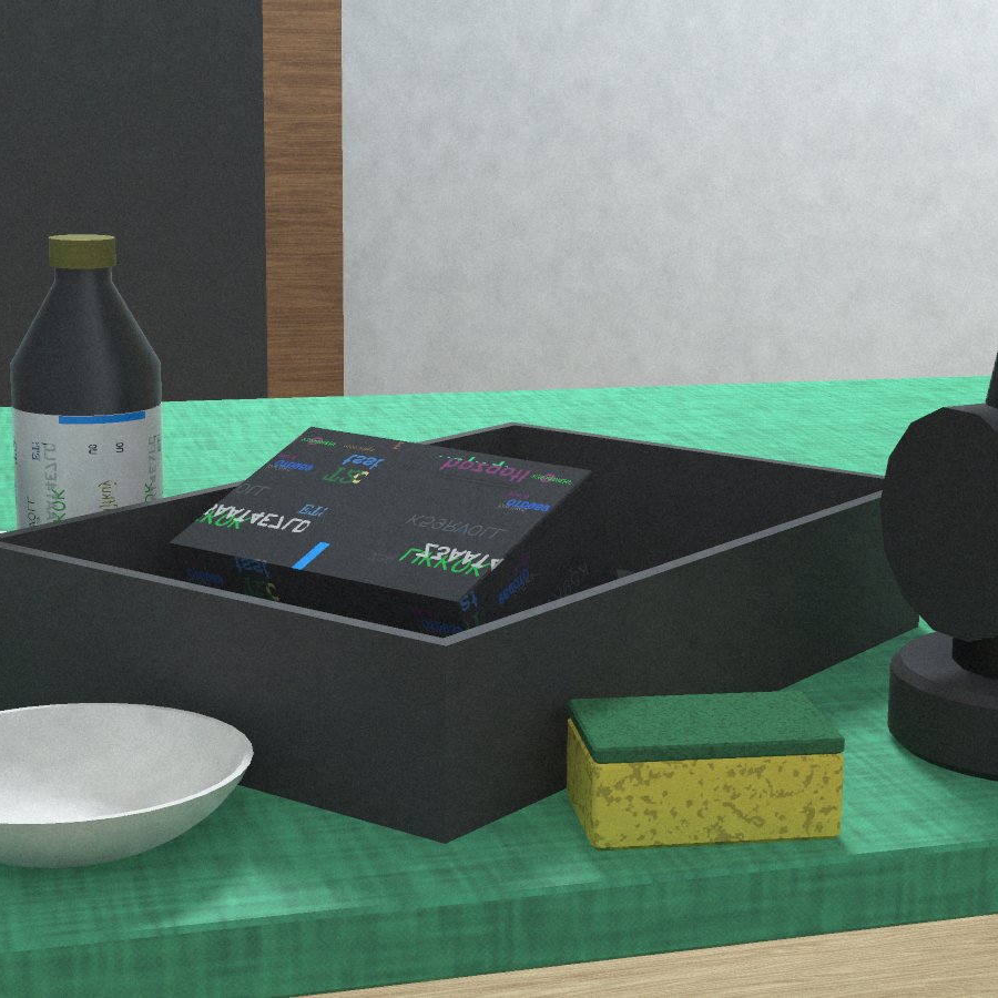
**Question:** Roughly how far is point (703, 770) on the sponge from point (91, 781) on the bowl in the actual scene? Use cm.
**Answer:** roughly 23.7 centimetres

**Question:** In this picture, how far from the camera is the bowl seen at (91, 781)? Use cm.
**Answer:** roughly 82.6 centimetres

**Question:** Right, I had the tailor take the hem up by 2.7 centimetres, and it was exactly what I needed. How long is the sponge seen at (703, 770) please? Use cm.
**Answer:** roughly 10.4 centimetres

